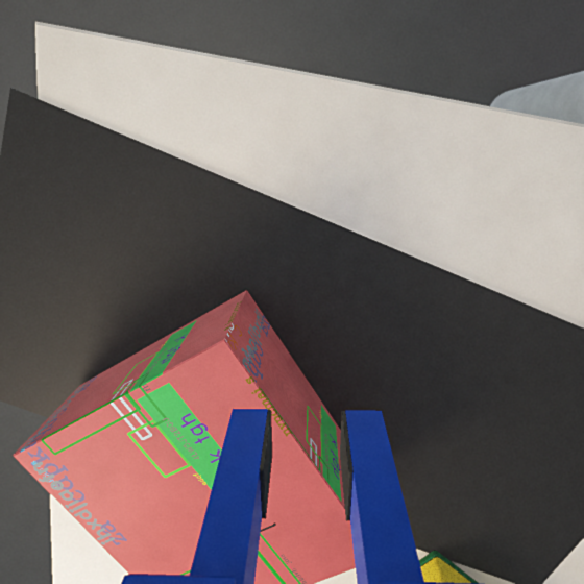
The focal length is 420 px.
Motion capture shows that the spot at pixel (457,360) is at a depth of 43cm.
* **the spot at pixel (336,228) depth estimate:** 39.1cm.
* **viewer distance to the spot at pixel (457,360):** 43cm.
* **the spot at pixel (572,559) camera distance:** 51.6cm.
